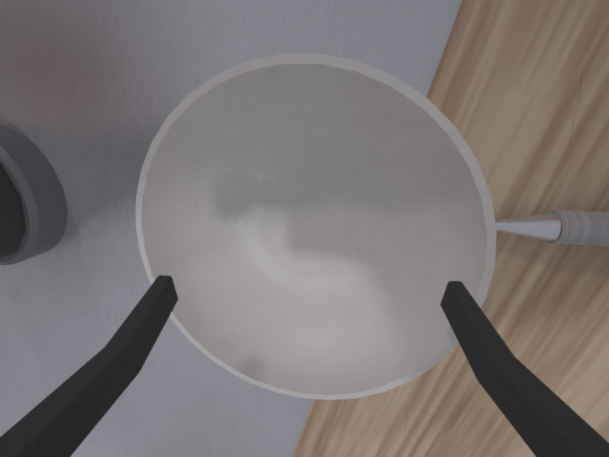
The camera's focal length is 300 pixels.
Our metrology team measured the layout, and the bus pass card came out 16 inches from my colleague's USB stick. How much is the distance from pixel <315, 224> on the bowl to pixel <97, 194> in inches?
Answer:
roughly 5.5 inches
